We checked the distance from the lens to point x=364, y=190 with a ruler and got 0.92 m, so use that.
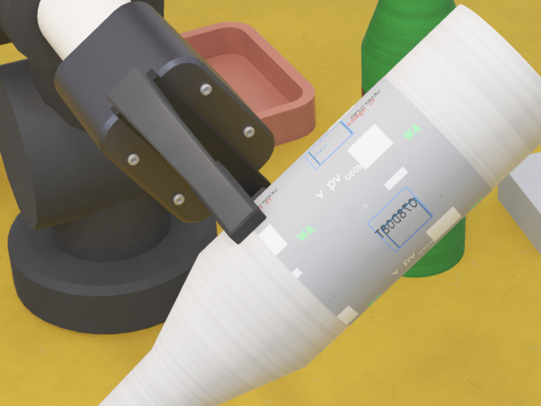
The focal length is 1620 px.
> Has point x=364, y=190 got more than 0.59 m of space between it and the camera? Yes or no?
Yes.
